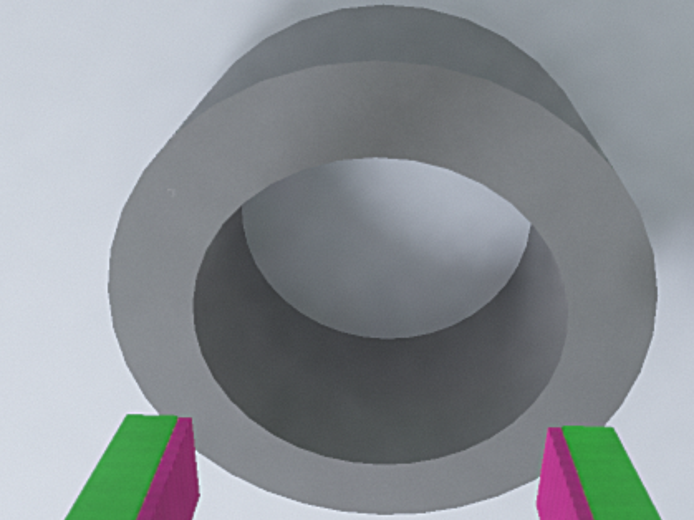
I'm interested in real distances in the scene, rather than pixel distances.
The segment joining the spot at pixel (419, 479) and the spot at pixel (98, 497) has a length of 0.084 metres.
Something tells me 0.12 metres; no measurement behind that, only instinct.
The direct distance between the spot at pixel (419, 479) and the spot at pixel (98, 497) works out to 0.084 metres.
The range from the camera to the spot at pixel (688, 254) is 0.181 metres.
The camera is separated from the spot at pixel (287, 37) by 0.147 metres.
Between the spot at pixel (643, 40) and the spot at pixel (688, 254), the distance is 0.06 metres.
